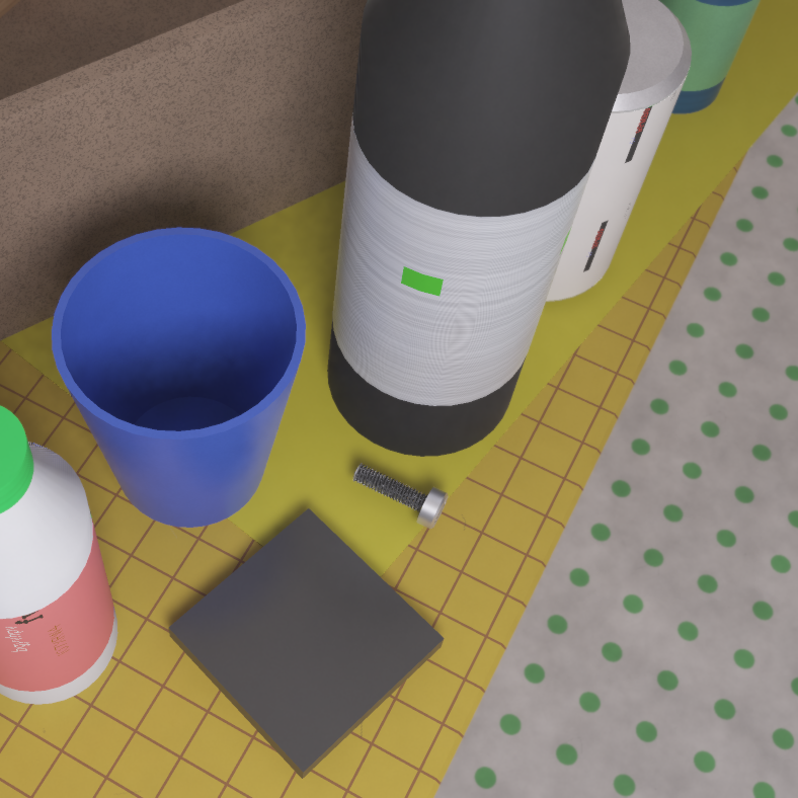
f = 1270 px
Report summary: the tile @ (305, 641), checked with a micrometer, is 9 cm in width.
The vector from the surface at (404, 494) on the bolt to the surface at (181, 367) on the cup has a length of 12.6 cm.
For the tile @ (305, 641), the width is 9 cm.
